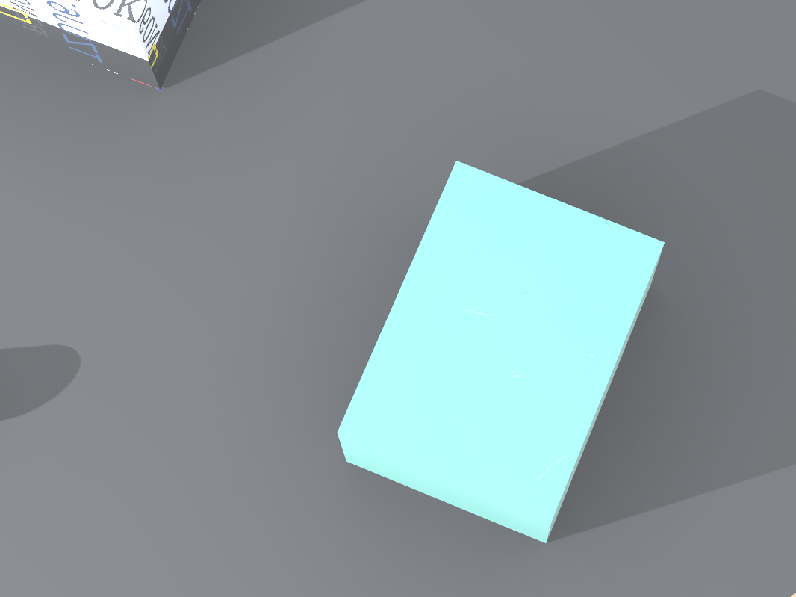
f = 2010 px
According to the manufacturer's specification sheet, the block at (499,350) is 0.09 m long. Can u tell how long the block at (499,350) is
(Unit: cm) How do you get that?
Actual size = 9.0 cm, as given
So the length is 9.0 cm.
